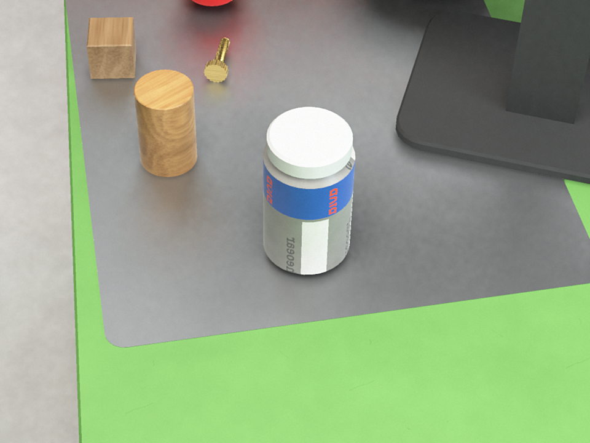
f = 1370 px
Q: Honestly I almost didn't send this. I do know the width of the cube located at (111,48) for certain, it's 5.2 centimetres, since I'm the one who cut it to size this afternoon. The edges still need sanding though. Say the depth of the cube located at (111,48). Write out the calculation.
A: Real size = 5.2 cm (from the question)
Edges: (86, 47), (135, 47)
Size in the image = 135 − 86 = 49 px
Depth = focal length × real size ÷ size in the image = 1370 × 5.2 ÷ 49 = 145.4 cm
